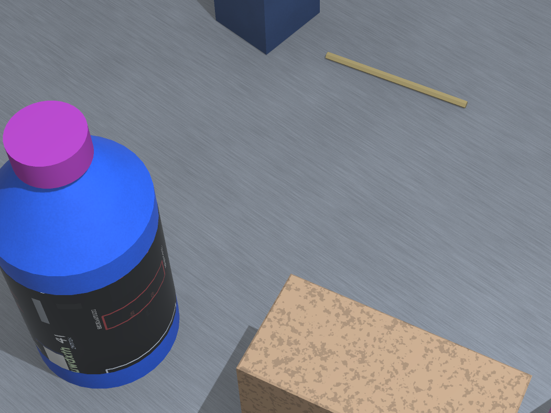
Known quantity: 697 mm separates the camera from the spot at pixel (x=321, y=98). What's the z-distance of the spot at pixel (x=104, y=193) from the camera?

The depth is 479 mm.

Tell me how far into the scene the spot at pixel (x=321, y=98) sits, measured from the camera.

The camera is 697 mm from the spot at pixel (x=321, y=98).

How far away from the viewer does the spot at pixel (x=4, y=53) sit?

The depth is 727 mm.

